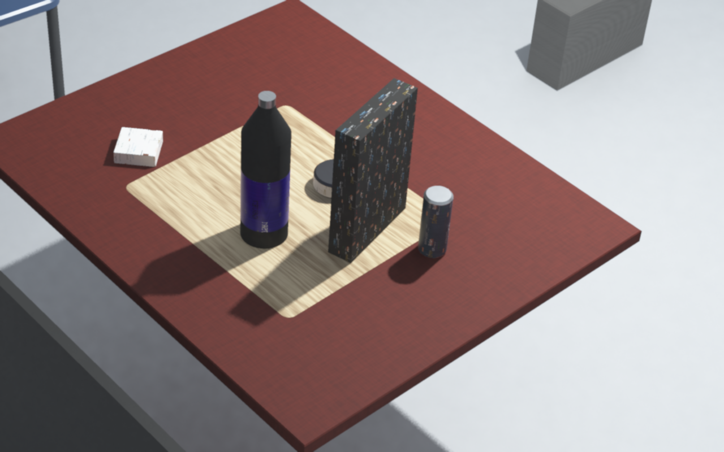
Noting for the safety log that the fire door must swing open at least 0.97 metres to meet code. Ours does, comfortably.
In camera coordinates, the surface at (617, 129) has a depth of 4.18 metres.
